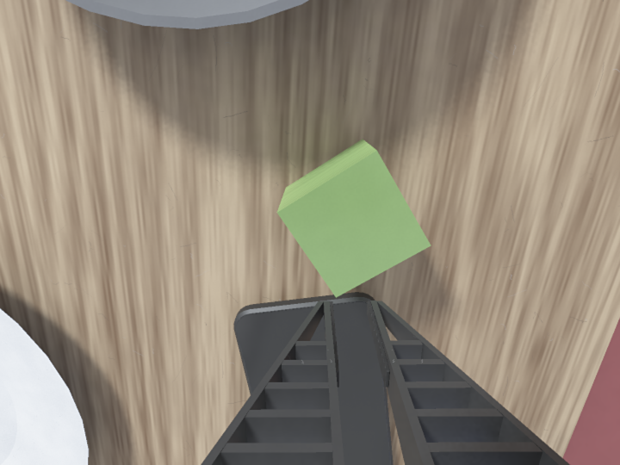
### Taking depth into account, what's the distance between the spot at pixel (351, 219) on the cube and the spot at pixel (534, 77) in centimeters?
around 10.3 cm

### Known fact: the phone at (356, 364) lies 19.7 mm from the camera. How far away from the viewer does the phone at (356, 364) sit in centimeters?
19.7 mm can't be right. It looks like about 19.7 cm.

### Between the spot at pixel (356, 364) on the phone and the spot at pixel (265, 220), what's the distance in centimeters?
around 9.2 cm

